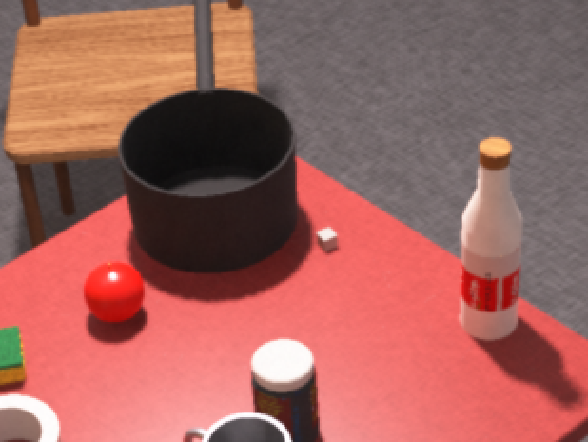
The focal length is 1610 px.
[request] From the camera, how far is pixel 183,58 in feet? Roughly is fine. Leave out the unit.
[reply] 9
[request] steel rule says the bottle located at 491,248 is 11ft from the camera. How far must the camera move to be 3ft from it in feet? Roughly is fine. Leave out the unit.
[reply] 8
